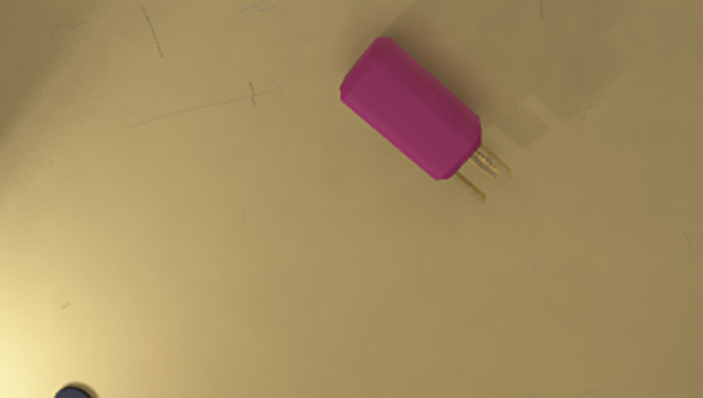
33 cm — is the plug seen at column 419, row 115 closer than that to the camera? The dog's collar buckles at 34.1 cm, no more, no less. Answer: yes
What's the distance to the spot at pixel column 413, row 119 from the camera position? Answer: 25.5 cm
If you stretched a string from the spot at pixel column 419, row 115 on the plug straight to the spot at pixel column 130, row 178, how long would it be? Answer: 11.9 cm
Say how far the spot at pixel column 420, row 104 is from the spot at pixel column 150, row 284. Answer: 14 cm
